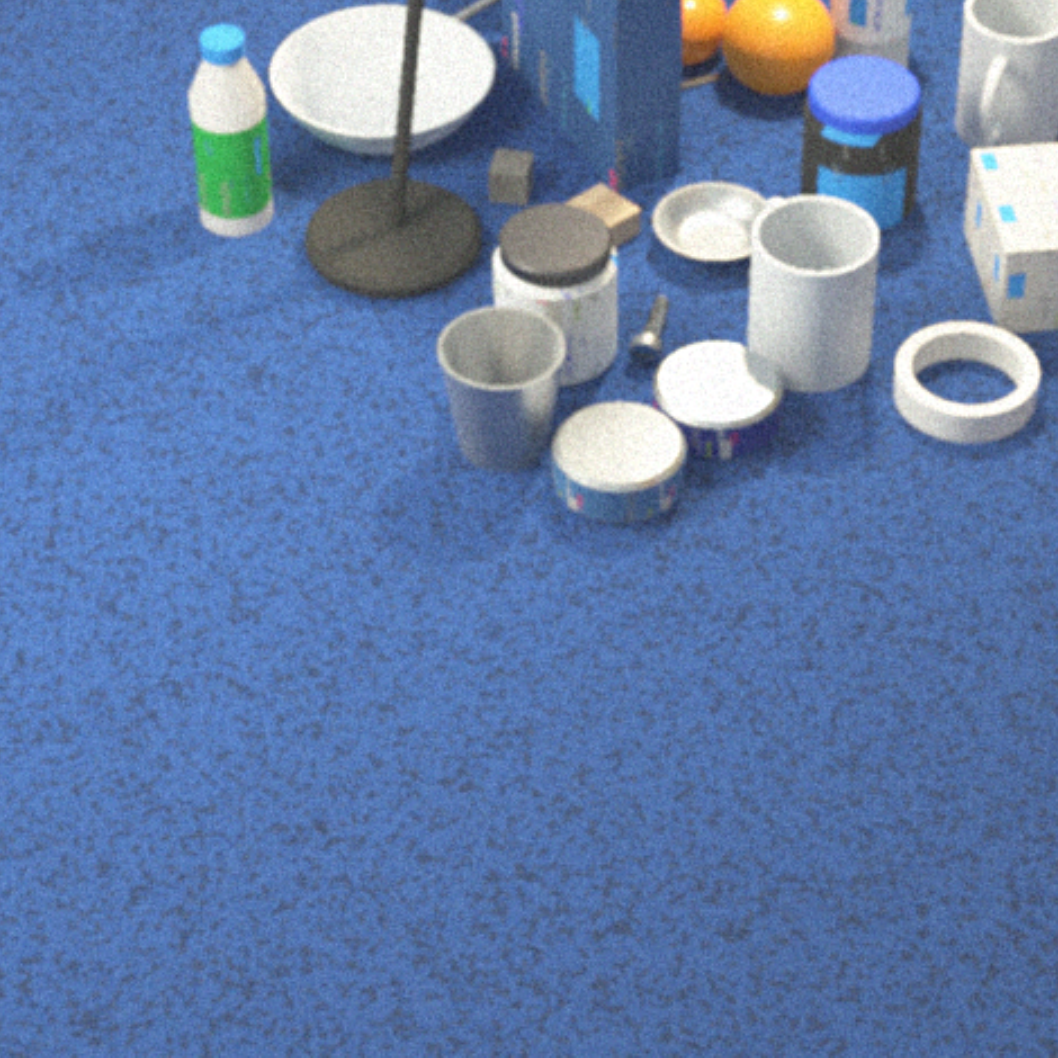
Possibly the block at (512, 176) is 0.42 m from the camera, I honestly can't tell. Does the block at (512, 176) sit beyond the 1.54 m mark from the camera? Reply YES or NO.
YES

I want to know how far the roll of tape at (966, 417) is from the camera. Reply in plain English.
The roll of tape at (966, 417) has a depth from the camera of 2.19 m.

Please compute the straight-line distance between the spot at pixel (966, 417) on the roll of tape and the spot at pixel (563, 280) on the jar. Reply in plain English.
The Euclidean distance from the spot at pixel (966, 417) on the roll of tape to the spot at pixel (563, 280) on the jar measures 0.28 m.

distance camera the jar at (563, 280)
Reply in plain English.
Relative to the camera, the jar at (563, 280) sits at a depth of 2.19 m.

